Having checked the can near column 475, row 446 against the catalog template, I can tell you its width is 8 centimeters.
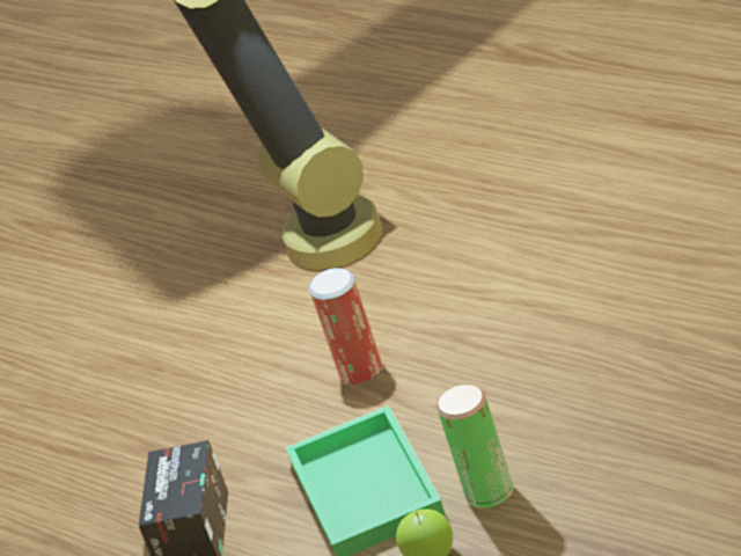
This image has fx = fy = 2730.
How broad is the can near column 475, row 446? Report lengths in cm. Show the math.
True size = 8.0 cm (your figure)
Answer: 8.0 cm
